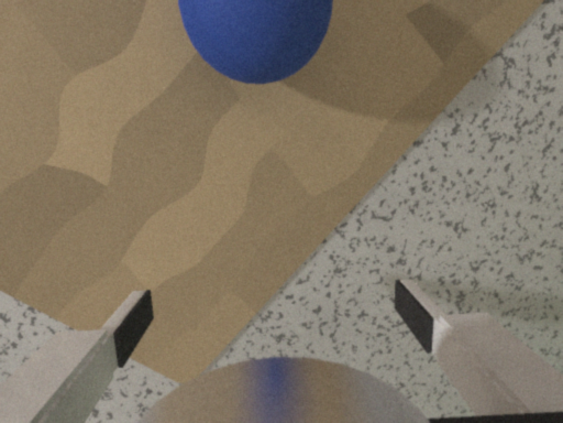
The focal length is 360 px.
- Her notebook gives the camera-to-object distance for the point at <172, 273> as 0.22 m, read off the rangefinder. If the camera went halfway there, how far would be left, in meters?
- 0.11 m.
